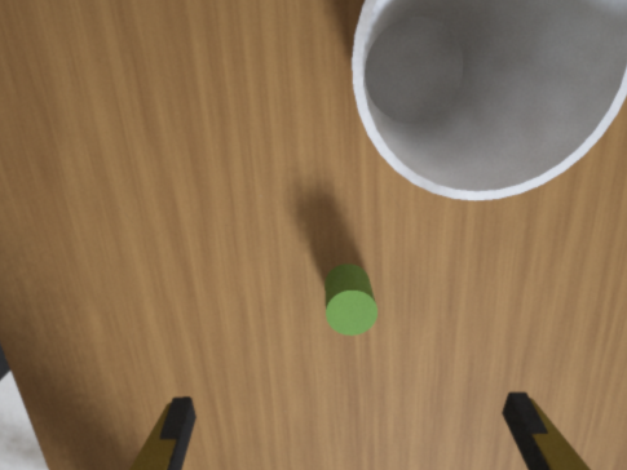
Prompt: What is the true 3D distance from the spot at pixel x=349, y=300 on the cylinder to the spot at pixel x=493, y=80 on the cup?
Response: 5.3 inches.

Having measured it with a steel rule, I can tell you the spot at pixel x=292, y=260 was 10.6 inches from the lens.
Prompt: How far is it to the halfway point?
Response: 5.3 inches.

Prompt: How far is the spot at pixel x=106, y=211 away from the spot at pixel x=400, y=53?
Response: 7.8 inches.

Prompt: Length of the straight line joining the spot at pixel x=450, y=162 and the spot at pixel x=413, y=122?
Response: 3 inches.

